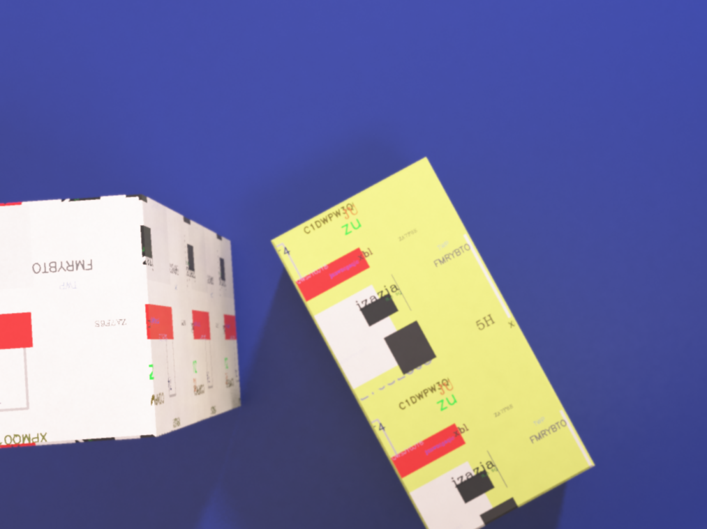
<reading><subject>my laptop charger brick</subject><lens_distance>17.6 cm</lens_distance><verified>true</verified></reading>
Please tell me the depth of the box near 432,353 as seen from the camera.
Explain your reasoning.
Actual span: about 6.2 cm
Opposite edges: (354, 395), (509, 311)
Apparent span = sqrt((509 - 354)^2 + (395 - 311)^2) = 176 px
Focal length: about 1560 px
Distance from the camera = focal length * actual span / apparent span = 1560 * 6.2 / 176 = 55.0 cm
